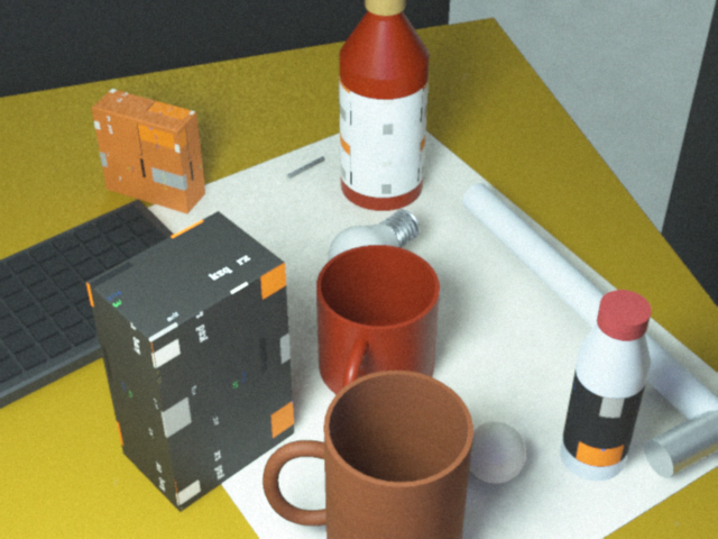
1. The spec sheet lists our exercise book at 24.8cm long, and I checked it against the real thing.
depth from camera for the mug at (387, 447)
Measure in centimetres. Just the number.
71.7
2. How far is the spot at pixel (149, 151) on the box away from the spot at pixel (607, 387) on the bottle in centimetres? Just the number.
42.3
